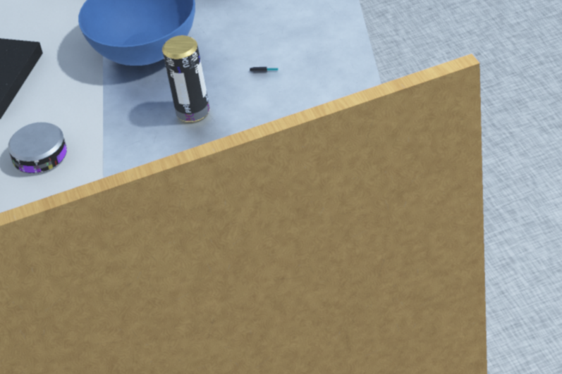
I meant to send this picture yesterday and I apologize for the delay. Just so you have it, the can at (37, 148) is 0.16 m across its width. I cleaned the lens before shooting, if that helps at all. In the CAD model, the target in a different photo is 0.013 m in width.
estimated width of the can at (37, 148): 0.16 m
